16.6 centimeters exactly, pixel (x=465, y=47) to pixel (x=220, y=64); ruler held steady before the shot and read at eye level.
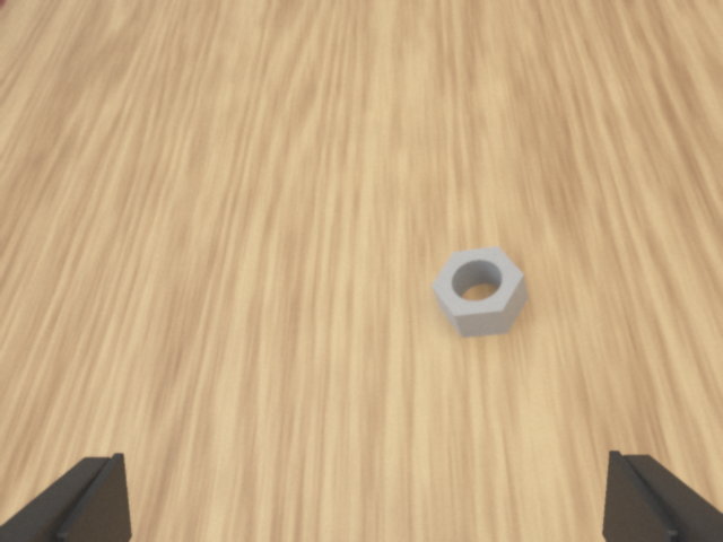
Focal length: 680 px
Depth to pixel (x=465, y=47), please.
About 37.8 centimeters.
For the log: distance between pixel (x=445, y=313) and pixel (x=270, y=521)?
About 10.2 centimeters.
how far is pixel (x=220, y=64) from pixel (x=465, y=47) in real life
16.6 centimeters.
